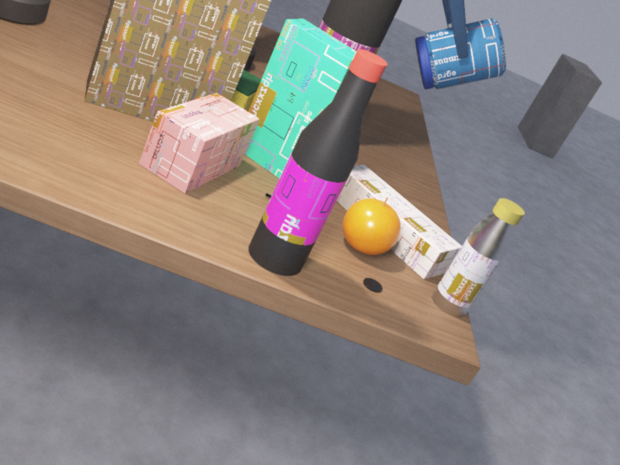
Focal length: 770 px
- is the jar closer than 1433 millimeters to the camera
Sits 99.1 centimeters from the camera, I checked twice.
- Yep.
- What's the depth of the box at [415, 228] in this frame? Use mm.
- Measured from the camera, the box at [415, 228] is 779 millimeters away.
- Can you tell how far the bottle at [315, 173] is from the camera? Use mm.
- The bottle at [315, 173] sits 620 millimeters from the camera.
